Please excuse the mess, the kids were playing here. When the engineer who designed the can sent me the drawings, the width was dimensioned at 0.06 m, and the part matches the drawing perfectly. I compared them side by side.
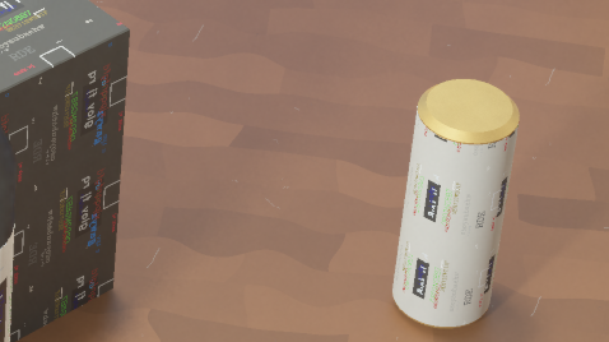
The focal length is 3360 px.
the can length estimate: 0.16 m.
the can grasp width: 0.06 m.
